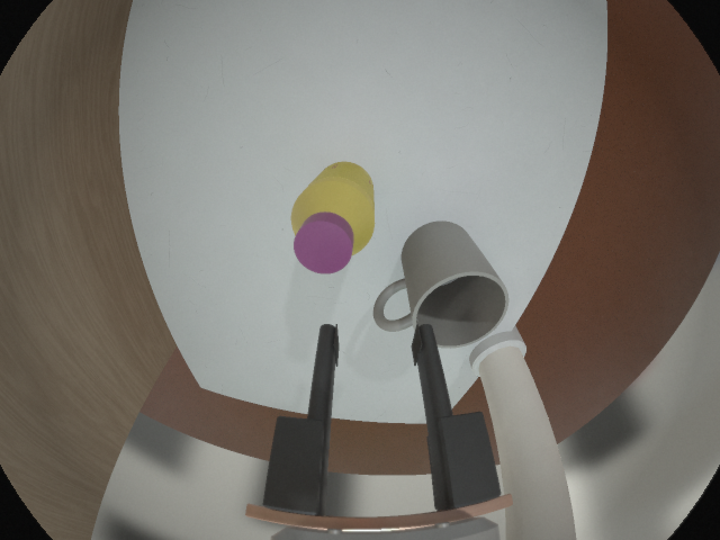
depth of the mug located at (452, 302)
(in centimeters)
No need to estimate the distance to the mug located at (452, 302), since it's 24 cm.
24 cm

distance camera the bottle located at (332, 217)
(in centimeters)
12.2 cm

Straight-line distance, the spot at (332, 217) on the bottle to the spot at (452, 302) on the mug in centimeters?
16.8 cm

